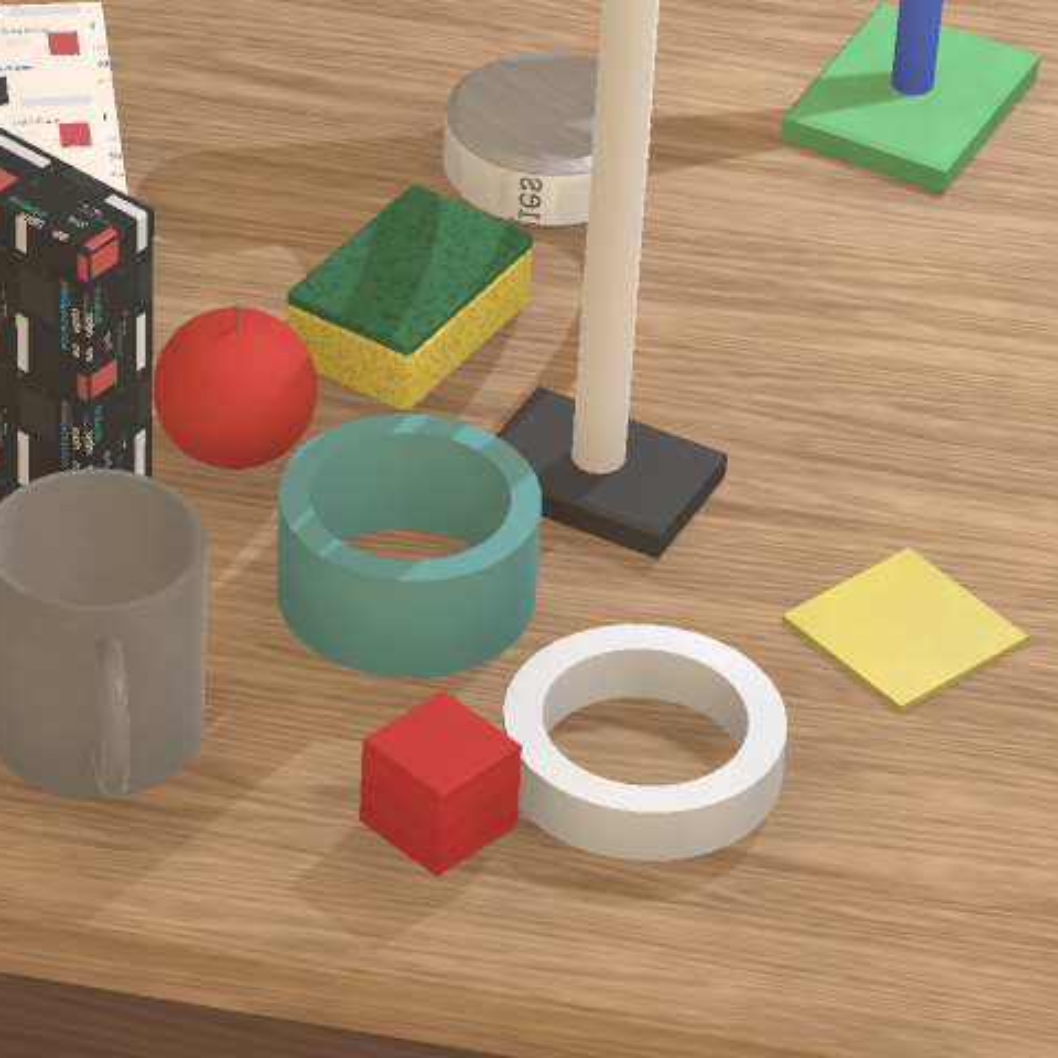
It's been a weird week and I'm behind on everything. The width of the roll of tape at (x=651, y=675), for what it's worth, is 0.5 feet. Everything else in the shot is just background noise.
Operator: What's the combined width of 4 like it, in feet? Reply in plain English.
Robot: It works out to 2 feet.
